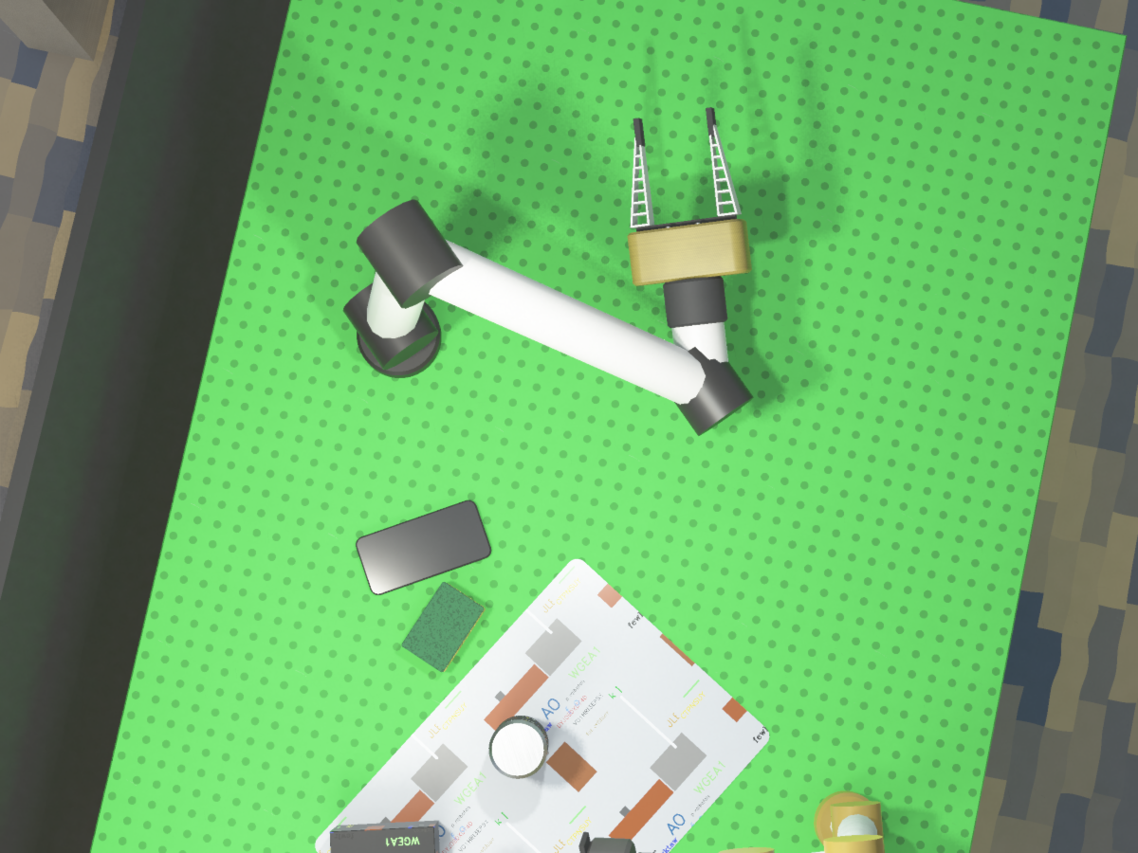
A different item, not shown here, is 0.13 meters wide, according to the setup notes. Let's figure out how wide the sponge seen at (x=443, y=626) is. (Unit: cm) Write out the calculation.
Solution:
Distance from the camera ~ 235.1 cm
Opposite edges: (422, 613), (463, 640)
Size in the image = sqrt((463 - 422)**2 + (640 - 613)**2) = 49 px
Focal length ~ 2000 px
Actual size = distance from the camera * size in the image / focal length = 235.1 * 49 / 2000 = 5.8 cm
